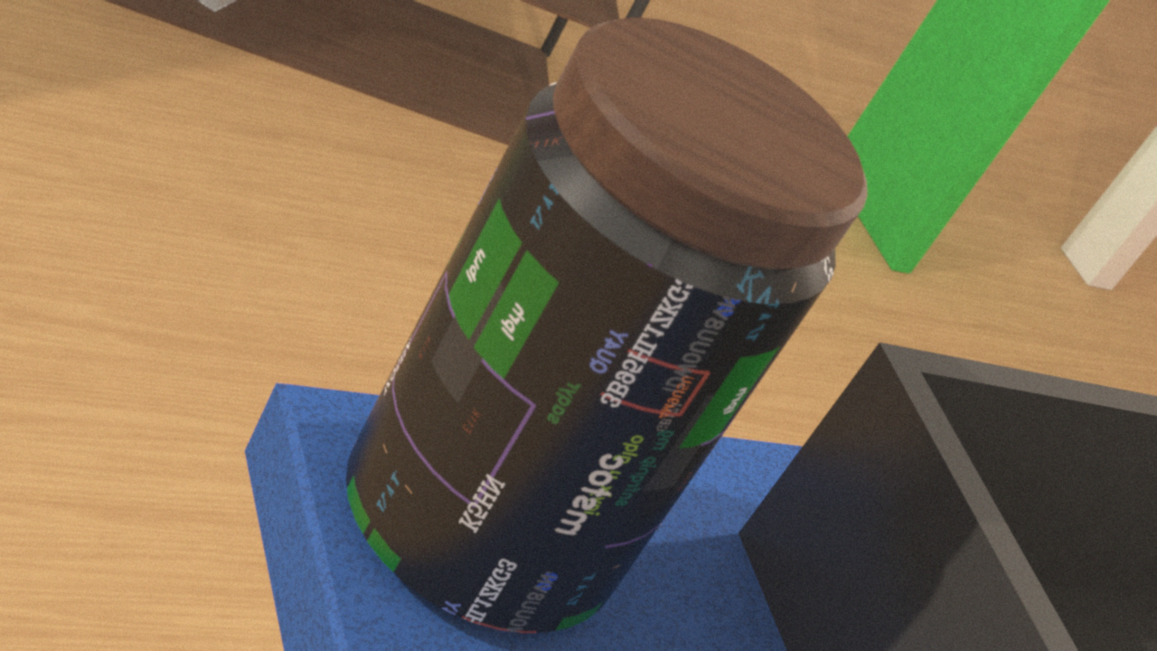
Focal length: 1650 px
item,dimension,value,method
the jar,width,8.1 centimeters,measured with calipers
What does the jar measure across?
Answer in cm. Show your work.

True size: about 8.1 cm (your figure)
So the width is 8.1 cm.
